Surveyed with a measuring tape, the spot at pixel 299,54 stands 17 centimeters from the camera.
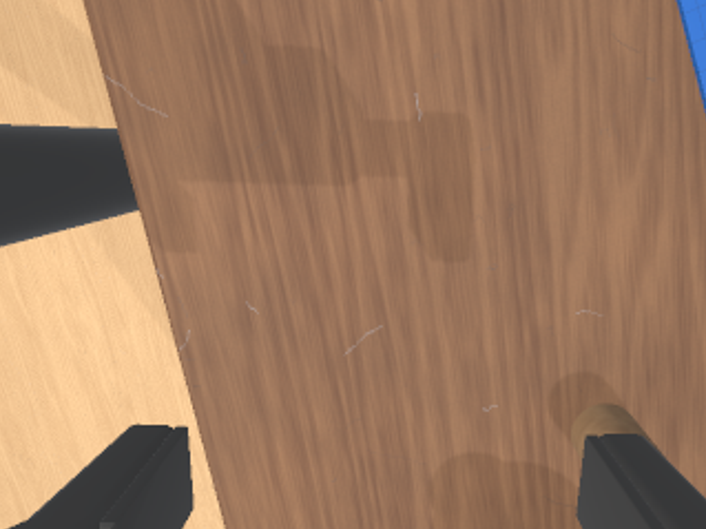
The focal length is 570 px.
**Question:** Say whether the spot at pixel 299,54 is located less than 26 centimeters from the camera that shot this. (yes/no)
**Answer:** yes

